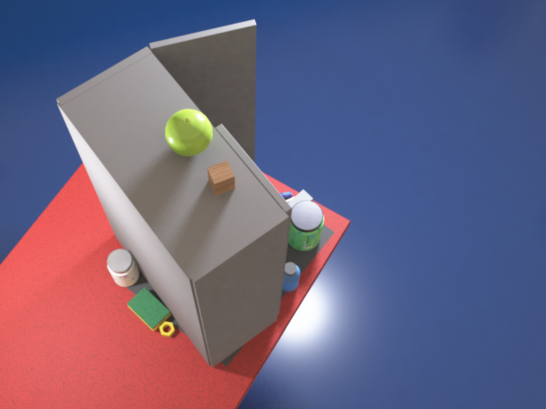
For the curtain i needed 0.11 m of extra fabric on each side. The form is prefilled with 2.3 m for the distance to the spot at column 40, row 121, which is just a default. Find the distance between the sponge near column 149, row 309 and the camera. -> roughly 1.81 m
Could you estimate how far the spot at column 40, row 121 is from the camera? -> roughly 2.95 m
